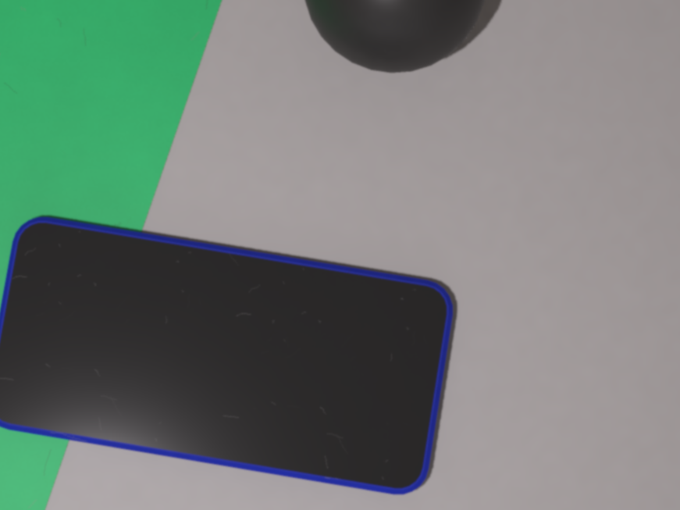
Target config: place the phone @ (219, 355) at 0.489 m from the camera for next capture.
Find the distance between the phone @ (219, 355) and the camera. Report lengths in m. Somewhere near 0.56 m.
